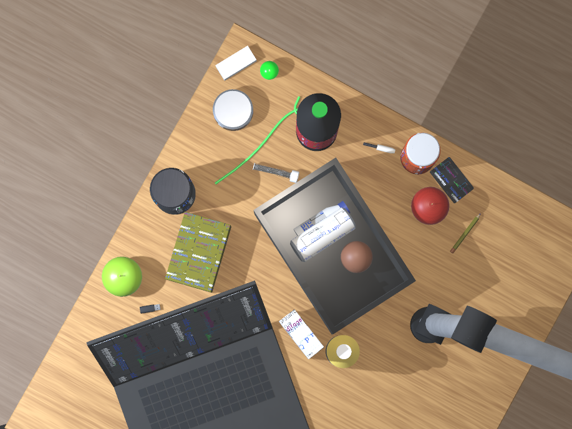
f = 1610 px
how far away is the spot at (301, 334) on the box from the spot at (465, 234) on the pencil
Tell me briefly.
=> My estimate is 0.44 m.
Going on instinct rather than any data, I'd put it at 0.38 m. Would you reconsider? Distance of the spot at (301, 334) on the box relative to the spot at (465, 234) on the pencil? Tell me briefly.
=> They're about 0.44 m apart.
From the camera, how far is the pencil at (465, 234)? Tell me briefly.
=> Around 3.39 m.
